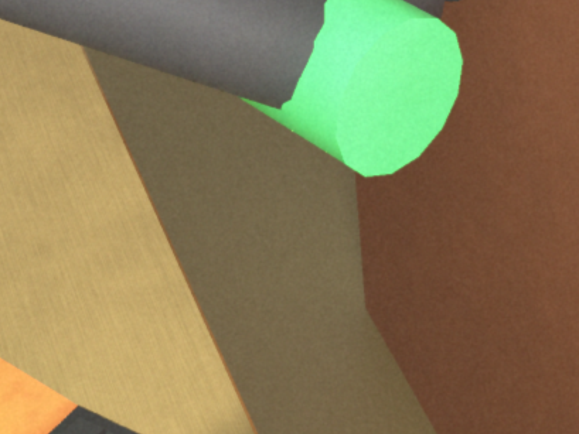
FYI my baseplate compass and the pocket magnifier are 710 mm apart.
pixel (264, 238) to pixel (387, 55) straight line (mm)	1373
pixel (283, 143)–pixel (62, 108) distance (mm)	1277
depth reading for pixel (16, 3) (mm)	767
